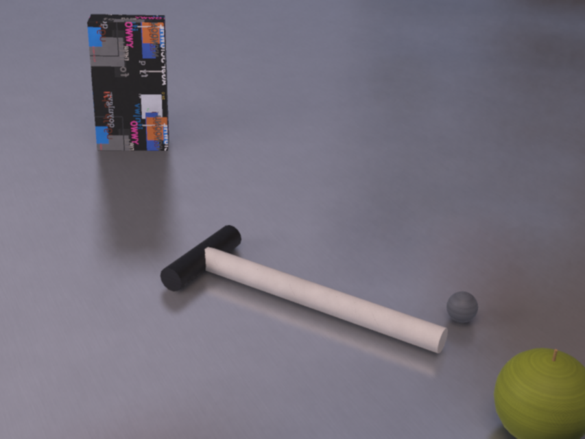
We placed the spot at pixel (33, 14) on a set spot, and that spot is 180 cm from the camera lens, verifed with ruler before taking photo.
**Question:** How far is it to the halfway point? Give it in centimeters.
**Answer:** 90 cm.

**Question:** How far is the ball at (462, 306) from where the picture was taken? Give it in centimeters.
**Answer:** 83.9 cm.

